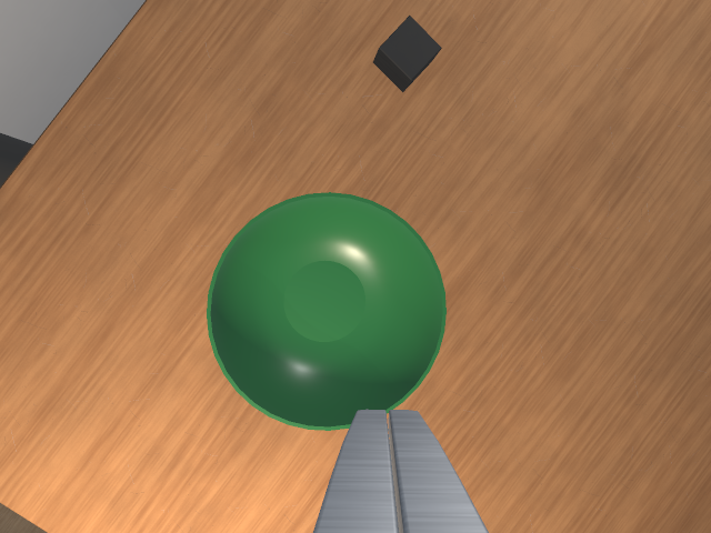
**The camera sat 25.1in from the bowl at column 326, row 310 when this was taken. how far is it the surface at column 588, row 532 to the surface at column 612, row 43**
25.2in

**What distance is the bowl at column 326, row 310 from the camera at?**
25.1in

